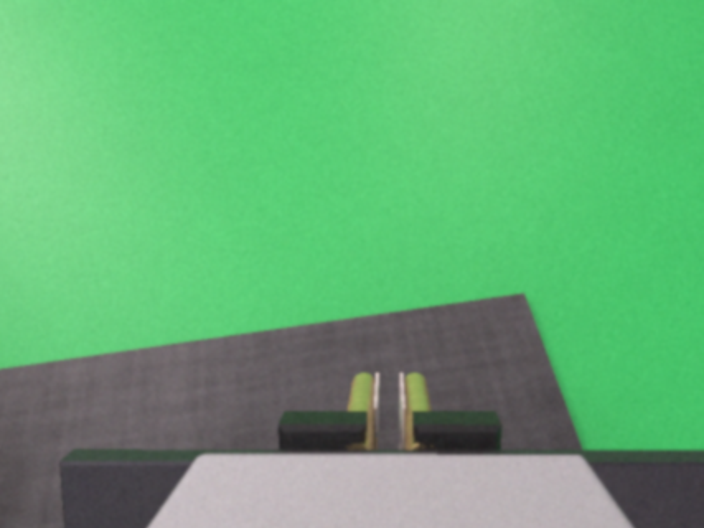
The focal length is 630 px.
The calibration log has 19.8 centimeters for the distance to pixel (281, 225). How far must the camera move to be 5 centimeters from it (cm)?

14.8

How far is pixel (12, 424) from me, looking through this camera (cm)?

15.9

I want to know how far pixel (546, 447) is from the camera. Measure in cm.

14.5

